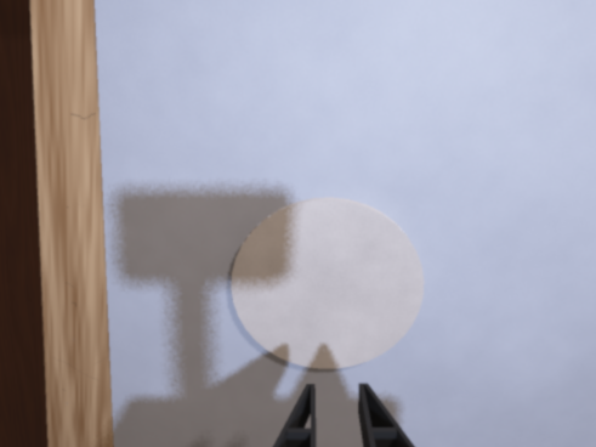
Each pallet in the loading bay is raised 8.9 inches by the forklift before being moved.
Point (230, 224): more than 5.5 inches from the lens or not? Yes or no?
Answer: yes
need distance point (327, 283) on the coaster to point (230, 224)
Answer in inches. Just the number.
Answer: 2.3
